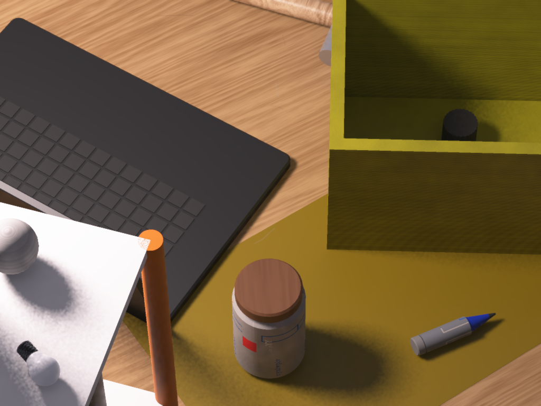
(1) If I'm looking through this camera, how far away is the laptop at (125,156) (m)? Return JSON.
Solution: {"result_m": 2.11}
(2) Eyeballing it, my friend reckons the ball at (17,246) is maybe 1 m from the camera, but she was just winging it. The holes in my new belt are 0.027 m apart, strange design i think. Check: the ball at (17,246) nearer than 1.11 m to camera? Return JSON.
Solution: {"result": false}
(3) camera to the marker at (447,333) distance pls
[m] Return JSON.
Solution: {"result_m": 1.98}
